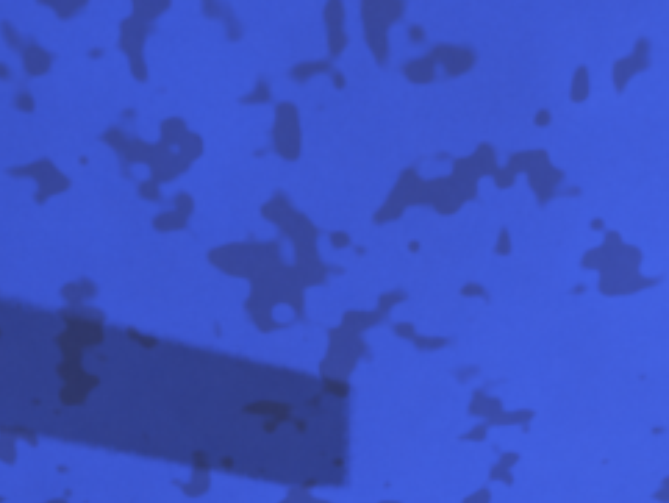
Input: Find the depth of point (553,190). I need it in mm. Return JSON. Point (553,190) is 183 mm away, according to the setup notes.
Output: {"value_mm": 183}
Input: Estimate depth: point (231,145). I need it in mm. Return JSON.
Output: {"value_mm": 178}
